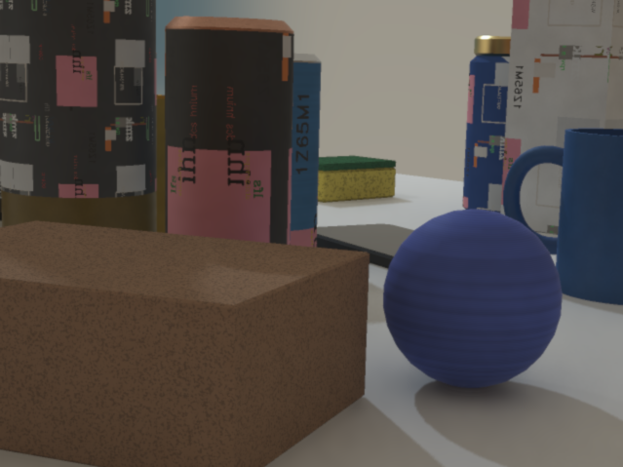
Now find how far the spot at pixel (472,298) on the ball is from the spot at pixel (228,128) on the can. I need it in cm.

13

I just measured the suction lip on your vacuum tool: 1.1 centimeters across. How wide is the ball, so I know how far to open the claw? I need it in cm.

6.4

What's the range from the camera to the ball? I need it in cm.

39.9

